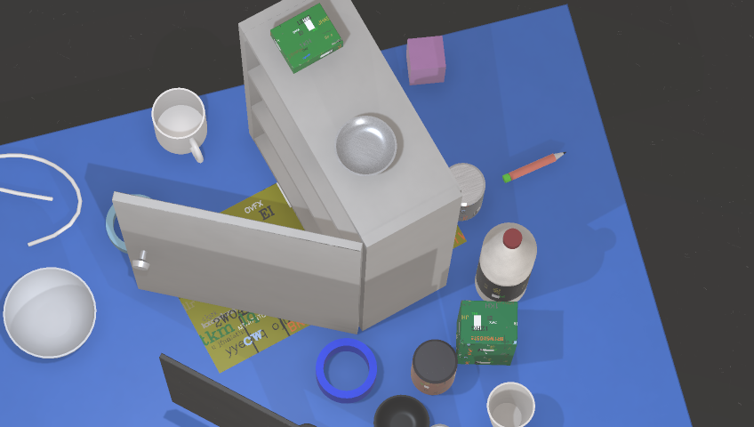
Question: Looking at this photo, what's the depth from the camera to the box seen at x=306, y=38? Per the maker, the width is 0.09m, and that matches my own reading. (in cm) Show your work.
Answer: Physical span = 9.0 cm (given)
Edge pixels: (281, 52), (332, 23)
Apparent span = sqrt((332 - 281)^2 + (52 - 23)^2) = 59 px
Focal length ≈ 2810 px
Depth = focal length * physical span / apparent span = 2810 * 9.0 / 59 = 428.6 cm
